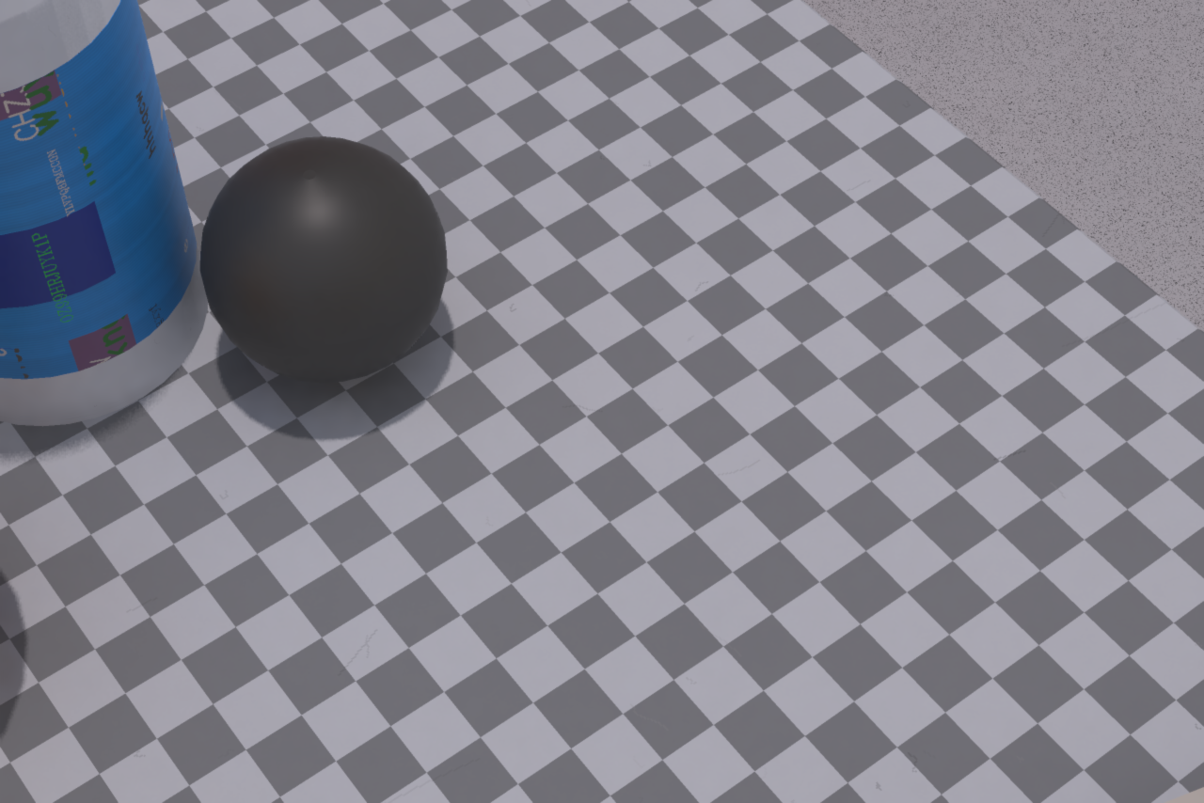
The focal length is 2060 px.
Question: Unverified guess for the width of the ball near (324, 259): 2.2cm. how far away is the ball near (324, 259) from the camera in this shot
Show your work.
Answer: True size ≈ 4.6 cm
Edges: (222, 327), (426, 191)
Size in pixels = √((426 − 222)² + (327 − 191)²) = 245 px
Depth = focal length × true size / size in pixels = 2060 × 4.6 / 245 = 38.7 cm
